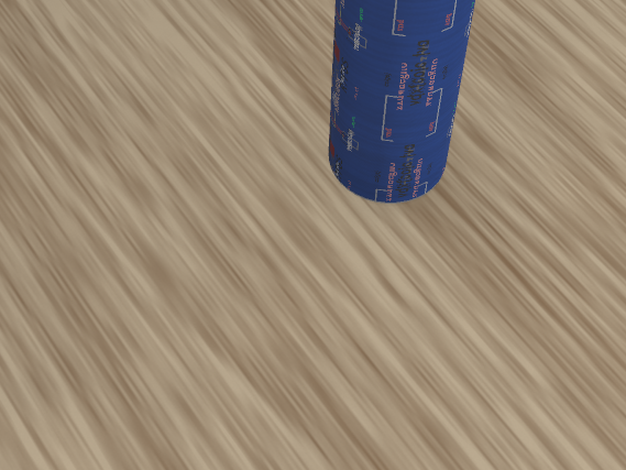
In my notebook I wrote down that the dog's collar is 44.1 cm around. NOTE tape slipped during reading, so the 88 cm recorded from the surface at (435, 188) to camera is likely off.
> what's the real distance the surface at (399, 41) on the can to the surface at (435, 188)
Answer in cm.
Approximately 10.8 cm.
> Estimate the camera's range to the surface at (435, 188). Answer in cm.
Approximately 51.2 cm.
